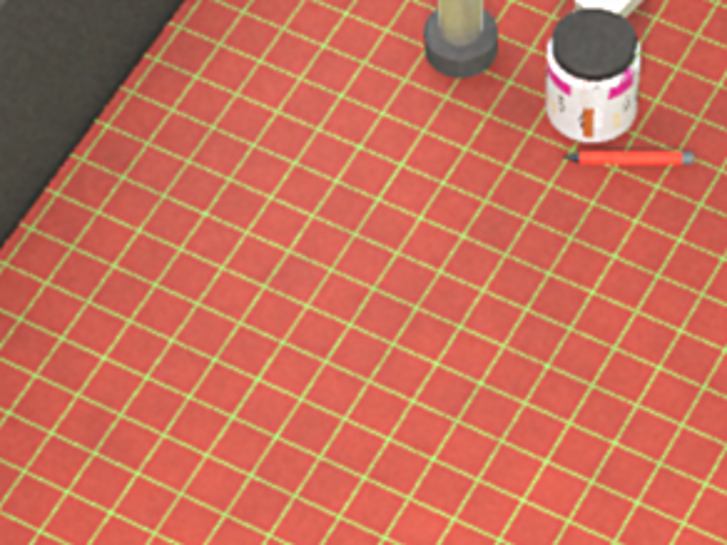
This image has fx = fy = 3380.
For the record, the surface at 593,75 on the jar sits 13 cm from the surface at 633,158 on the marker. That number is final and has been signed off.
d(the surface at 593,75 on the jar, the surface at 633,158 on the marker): 13 cm
